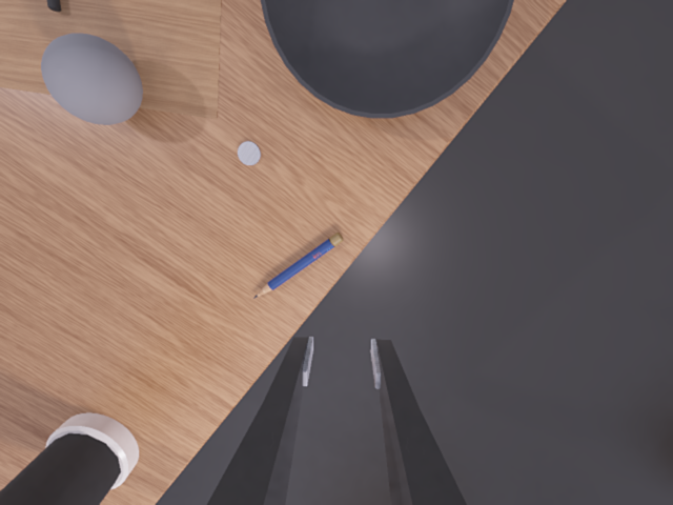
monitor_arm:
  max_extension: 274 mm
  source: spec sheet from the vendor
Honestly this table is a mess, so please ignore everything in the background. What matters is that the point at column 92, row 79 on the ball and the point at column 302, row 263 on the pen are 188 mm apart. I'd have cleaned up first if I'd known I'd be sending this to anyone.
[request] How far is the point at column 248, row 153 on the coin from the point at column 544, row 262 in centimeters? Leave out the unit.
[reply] 96.4
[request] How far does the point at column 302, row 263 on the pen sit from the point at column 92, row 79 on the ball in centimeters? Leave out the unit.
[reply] 18.8
